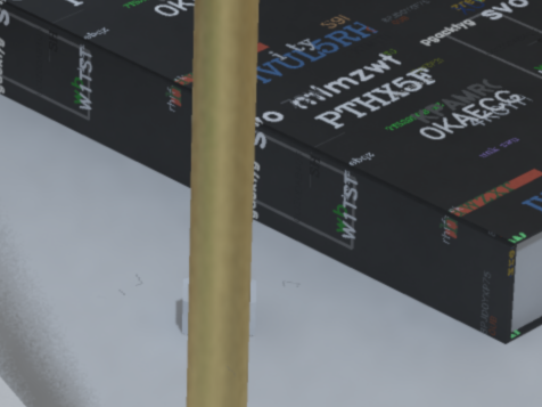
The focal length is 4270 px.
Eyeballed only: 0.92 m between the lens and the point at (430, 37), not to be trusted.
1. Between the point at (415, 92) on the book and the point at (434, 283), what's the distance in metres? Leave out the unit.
0.069
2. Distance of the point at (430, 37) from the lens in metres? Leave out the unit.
1.21
